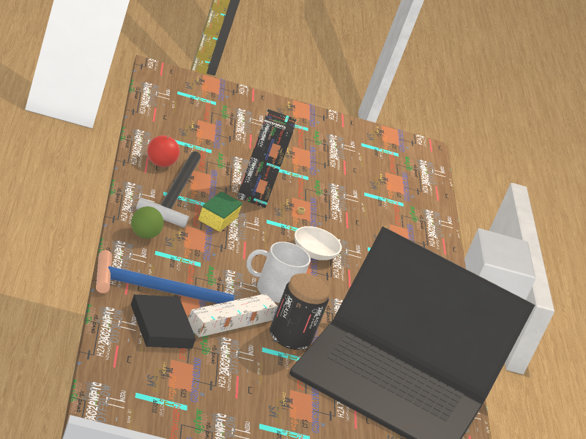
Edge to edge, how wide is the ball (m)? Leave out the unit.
0.06
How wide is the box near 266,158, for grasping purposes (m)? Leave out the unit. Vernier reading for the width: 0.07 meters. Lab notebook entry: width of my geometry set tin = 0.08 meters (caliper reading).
0.07
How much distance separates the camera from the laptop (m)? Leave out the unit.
3.38
